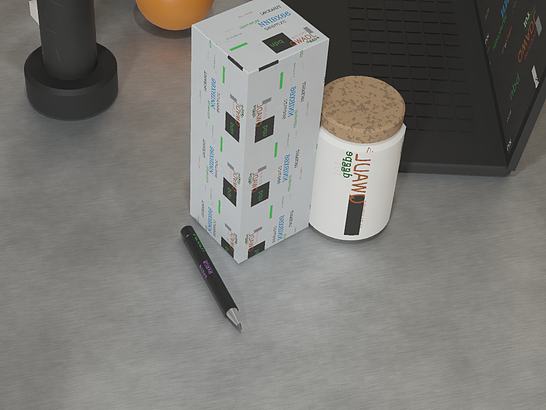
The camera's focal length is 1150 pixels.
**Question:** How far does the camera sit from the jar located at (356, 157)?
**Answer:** Estimated at 0.91m.

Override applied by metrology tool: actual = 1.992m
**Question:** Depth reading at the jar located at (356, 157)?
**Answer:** That's given as 1.992m.

